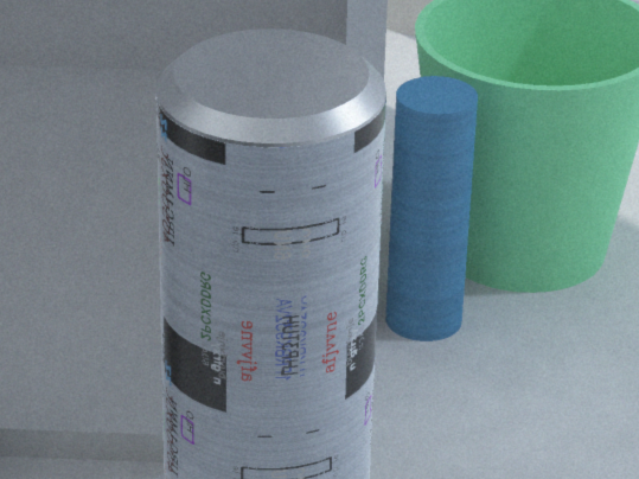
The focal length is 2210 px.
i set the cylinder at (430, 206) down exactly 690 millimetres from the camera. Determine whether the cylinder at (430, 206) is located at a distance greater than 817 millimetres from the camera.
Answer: No
